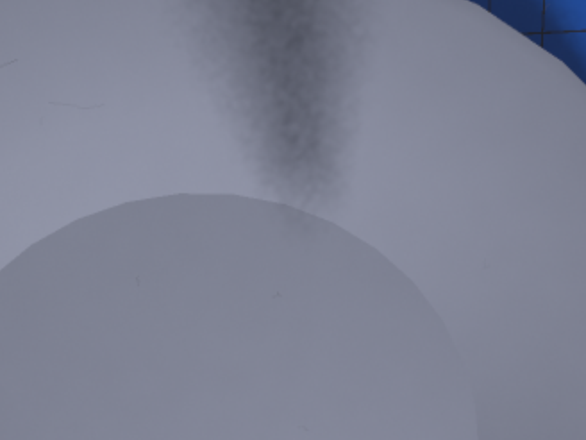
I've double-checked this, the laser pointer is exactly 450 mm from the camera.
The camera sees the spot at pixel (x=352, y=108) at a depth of 165 mm.
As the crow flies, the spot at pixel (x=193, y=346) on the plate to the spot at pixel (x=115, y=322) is 20 mm.
